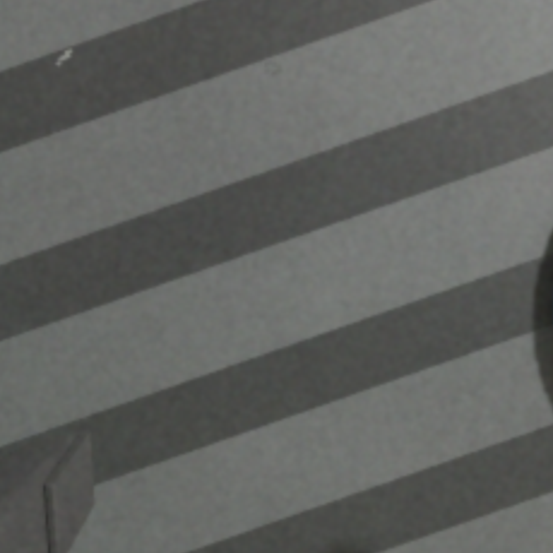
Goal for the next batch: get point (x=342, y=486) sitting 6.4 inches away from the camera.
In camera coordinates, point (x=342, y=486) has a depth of 7.5 inches.
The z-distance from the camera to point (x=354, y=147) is 6.9 inches.
